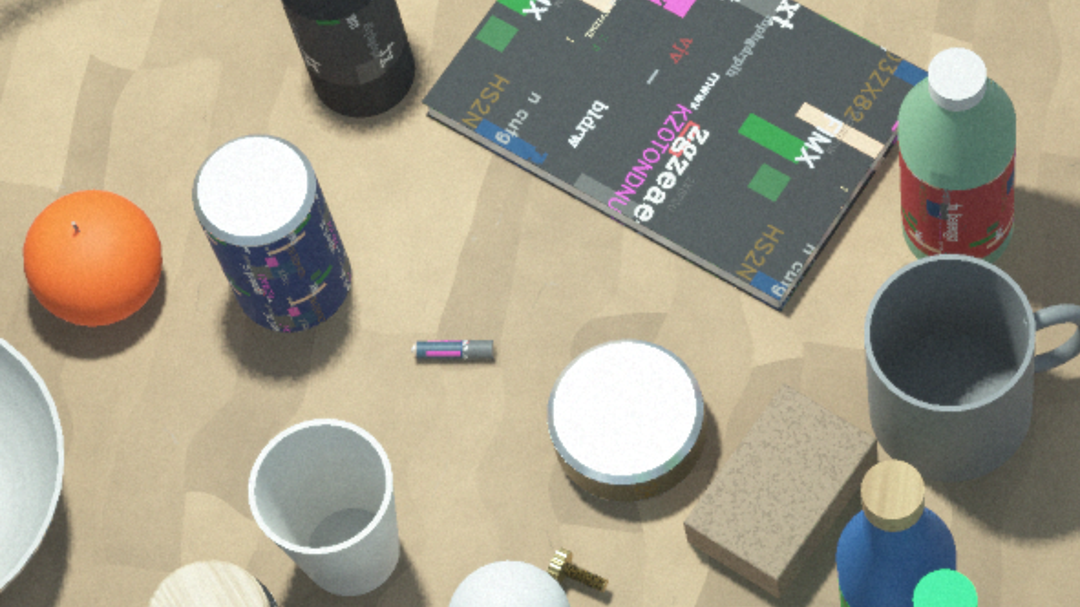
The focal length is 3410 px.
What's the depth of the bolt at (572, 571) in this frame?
1.83 m.
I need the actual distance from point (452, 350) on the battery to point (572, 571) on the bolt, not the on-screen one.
0.15 m.
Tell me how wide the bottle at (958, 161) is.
0.06 m.
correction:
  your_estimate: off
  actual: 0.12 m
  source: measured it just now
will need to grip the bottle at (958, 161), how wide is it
0.12 m.
